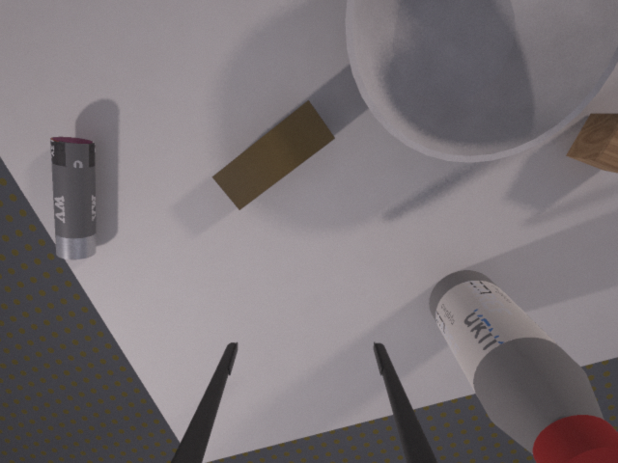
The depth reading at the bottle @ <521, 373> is 0.145 m.
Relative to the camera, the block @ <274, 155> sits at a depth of 0.186 m.
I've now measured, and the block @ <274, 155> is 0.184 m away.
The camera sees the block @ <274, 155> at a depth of 0.184 m.
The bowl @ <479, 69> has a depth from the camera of 0.184 m.
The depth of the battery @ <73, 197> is 0.197 m.
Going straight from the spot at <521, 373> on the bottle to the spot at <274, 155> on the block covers 0.149 m.
